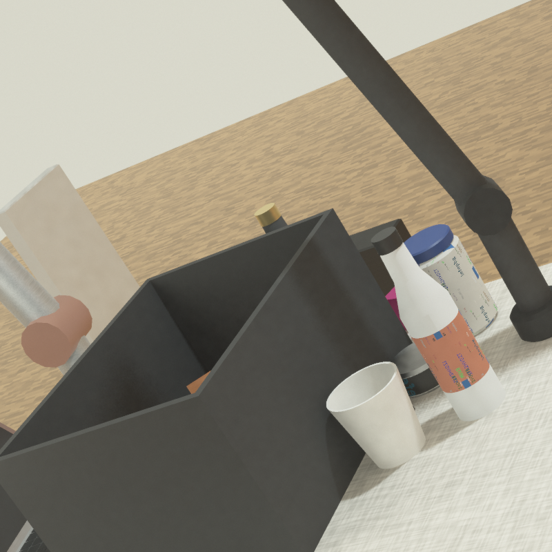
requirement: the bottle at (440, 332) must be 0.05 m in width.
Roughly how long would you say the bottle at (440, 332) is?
0.24 m
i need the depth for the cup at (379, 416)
1.61 m
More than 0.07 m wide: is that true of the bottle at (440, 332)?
No
